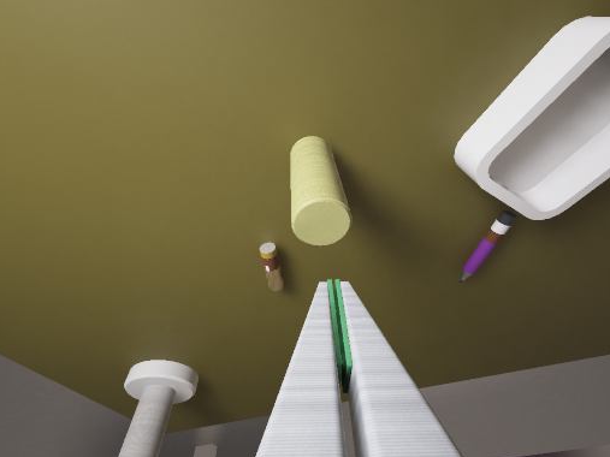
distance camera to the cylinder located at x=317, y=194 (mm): 131
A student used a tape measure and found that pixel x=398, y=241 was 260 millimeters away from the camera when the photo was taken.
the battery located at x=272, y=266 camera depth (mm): 252
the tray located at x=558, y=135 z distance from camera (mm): 201
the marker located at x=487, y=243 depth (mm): 254
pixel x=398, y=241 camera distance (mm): 260
